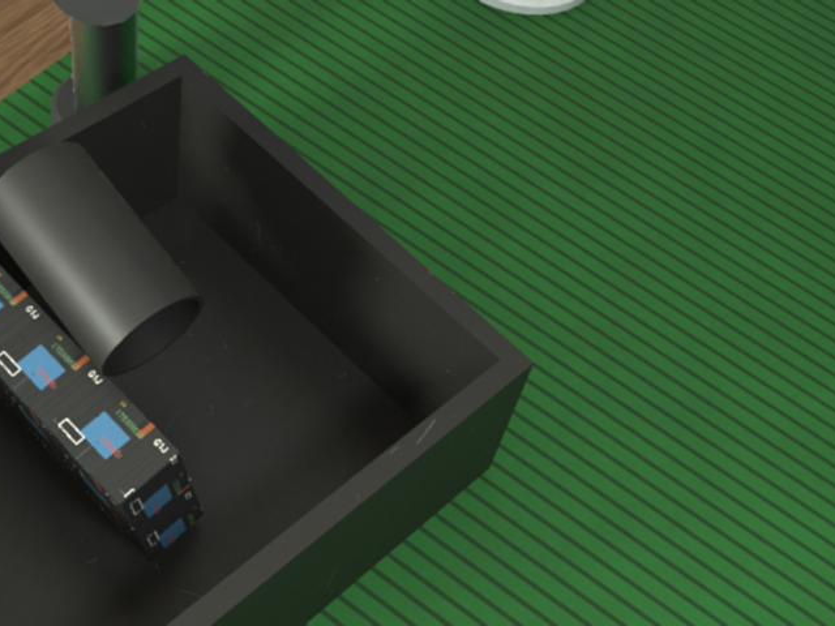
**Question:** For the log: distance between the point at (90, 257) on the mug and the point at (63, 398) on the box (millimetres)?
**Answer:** 79 mm

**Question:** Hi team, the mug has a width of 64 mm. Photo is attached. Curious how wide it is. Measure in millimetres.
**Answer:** 64 mm

